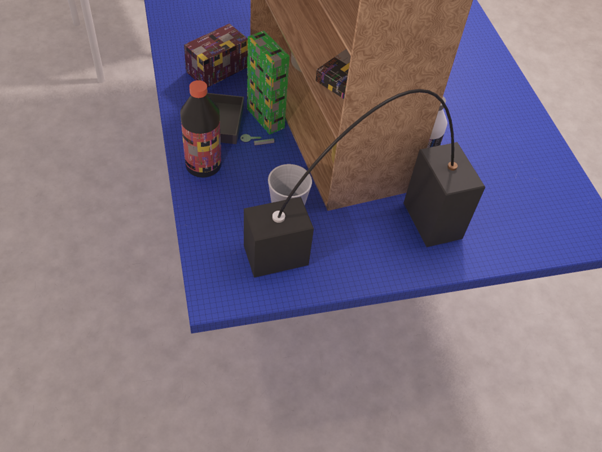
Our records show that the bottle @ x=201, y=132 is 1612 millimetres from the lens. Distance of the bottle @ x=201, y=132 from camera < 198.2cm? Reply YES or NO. YES
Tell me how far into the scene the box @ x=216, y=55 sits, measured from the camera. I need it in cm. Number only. 188.6
